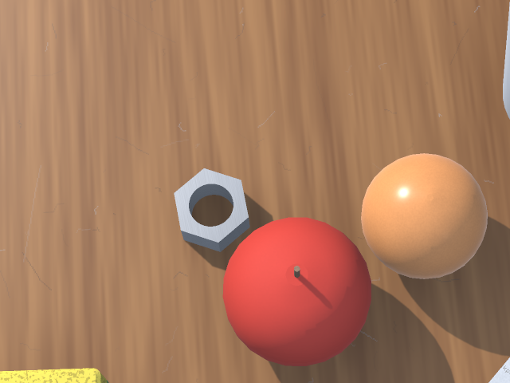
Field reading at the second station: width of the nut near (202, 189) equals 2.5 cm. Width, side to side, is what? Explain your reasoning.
True size ~ 2.5 cm, as given
So the width is 2.5 cm.
